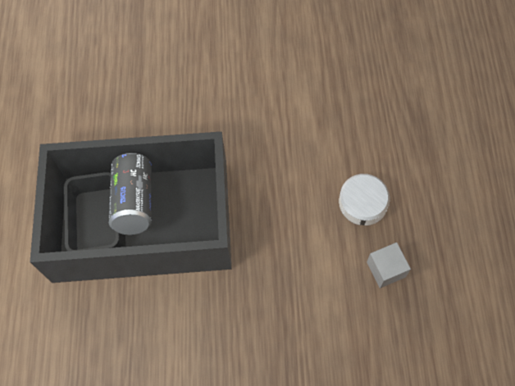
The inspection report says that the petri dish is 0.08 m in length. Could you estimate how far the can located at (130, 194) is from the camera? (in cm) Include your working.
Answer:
Real size ~ 13.1 cm
Edge pixels: (130, 153), (130, 233)
Size in the image = 233 - 153 = 80 px
Focal length ~ 700 px
Distance from the camera = focal length * real size / size in the image = 700 * 13.1 / 80 = 114.6 cm
